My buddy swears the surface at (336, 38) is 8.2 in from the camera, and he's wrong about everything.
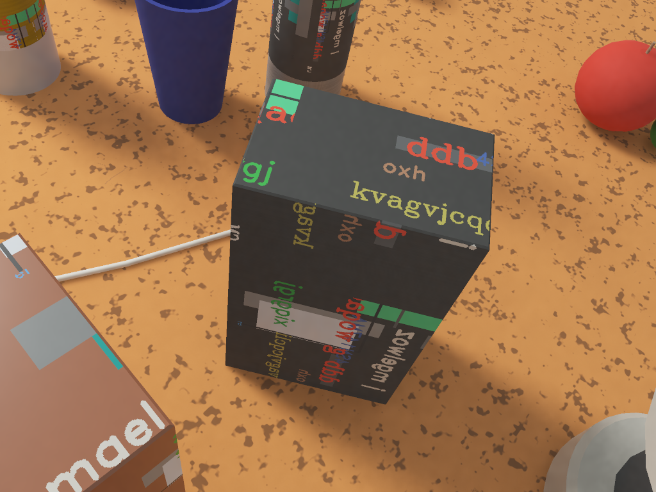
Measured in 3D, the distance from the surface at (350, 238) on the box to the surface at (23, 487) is 5.4 in.
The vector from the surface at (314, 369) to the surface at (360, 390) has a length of 1.2 in.
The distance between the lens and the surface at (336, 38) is 16.6 in.
